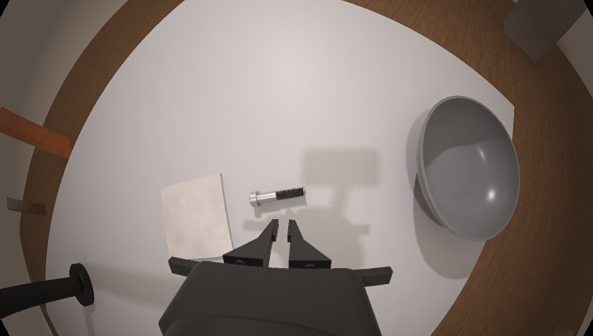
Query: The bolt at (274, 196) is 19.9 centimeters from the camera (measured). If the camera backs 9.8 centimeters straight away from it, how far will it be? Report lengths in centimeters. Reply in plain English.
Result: That comes to 29.7 centimeters.
